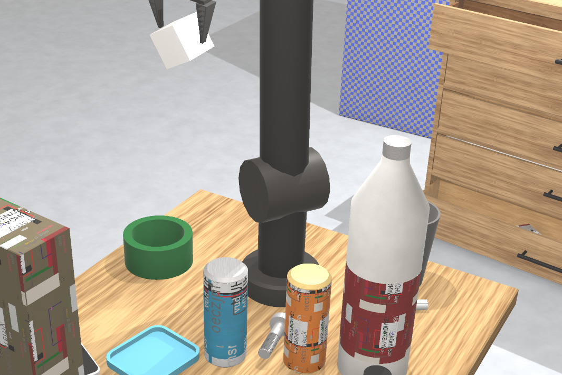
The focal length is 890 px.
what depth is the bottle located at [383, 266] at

986 millimeters

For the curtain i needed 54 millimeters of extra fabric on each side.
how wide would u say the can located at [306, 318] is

52 millimeters

